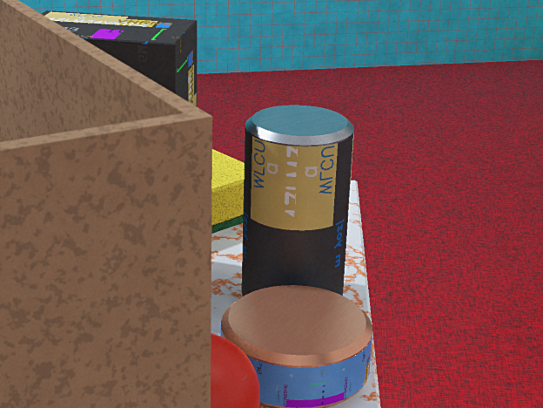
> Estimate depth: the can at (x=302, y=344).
52.3 centimetres
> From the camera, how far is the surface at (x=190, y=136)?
28.6 centimetres
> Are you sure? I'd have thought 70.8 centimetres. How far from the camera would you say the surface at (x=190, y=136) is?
28.6 centimetres
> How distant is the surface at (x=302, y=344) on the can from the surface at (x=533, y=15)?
337.4 centimetres
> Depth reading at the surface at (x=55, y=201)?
27 centimetres
